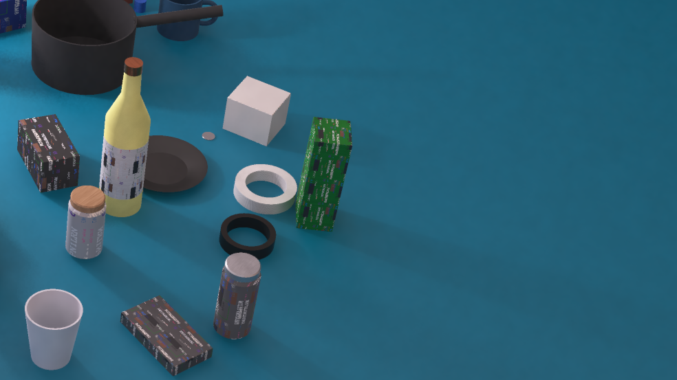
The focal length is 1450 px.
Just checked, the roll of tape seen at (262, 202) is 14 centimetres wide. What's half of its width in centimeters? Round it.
7 centimetres
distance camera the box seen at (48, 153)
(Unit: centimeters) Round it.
318 centimetres
